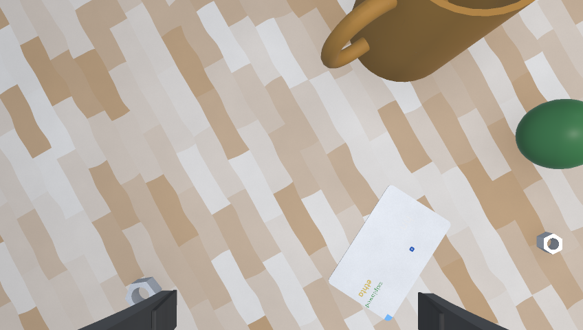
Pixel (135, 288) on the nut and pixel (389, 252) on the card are 184 mm apart.
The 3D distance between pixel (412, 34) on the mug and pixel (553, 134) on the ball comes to 112 mm.
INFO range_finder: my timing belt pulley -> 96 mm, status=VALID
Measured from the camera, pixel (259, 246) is 221 mm away.
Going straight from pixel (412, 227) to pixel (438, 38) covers 130 mm.
